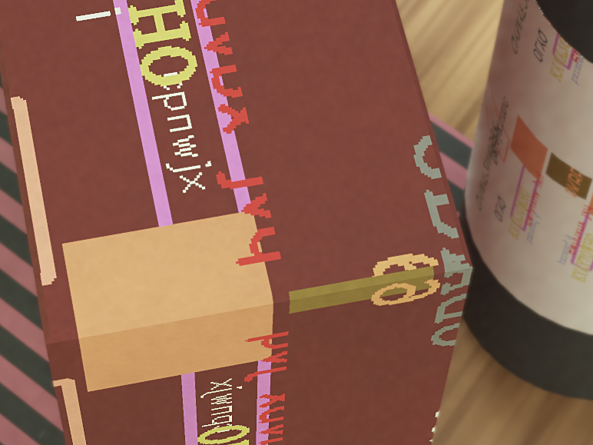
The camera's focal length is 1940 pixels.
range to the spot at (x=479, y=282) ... 19.9 inches
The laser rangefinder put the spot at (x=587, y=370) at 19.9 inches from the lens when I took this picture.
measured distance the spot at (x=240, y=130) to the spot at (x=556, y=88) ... 7 inches
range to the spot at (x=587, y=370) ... 19.9 inches
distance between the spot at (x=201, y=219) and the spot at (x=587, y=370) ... 11.2 inches
